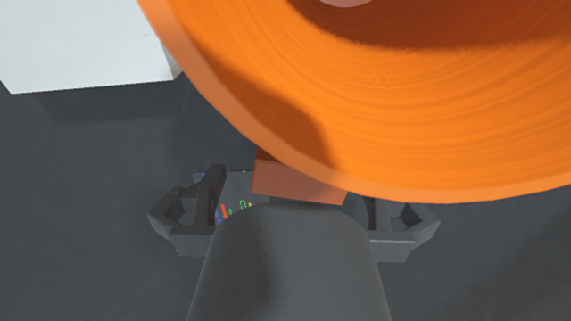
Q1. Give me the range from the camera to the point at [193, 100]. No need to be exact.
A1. 6 inches

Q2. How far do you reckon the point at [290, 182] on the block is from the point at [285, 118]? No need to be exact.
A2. 4 inches

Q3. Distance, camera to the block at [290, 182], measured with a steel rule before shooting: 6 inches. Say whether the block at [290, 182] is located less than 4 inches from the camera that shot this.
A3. No

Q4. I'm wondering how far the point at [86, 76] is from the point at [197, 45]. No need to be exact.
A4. 4 inches

